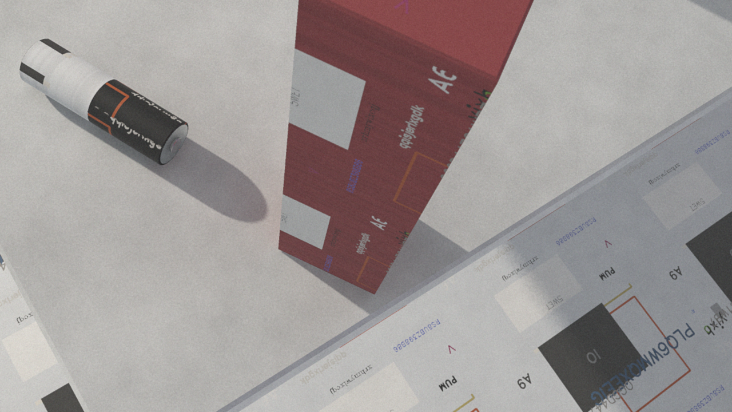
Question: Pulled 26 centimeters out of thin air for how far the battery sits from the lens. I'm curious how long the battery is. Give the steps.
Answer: Distance from the camera ≈ 31.5 cm
Endpoints: (26, 53), (180, 147)
Apparent size = √((180 - 26)² + (147 - 53)²) = 180 px
Focal length ≈ 760 px
Actual size = distance from the camera × apparent size / focal length = 31.5 × 180 / 760 = 7.5 cm
